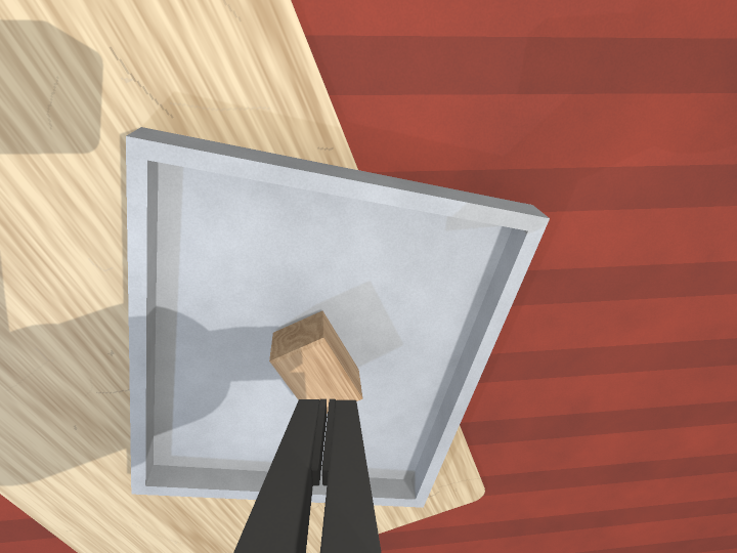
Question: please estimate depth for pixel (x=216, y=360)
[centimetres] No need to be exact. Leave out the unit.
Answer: 21

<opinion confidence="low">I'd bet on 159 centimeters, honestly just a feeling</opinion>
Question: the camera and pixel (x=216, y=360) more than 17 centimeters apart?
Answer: Yes

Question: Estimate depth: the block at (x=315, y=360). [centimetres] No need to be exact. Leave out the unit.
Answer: 19

